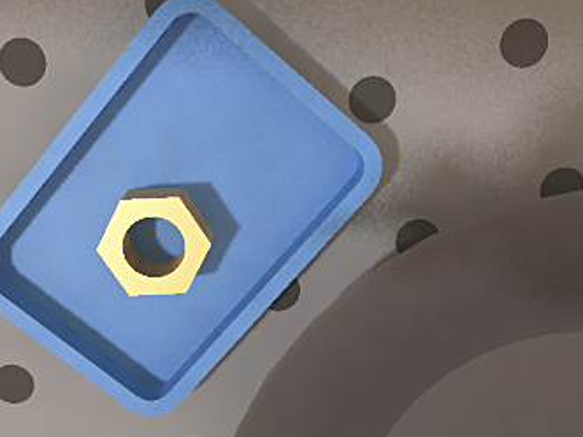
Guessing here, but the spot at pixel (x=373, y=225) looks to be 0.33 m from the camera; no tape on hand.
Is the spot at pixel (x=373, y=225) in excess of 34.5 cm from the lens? No.
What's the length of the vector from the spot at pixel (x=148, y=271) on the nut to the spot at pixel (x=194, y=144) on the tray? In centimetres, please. 4.5 cm.
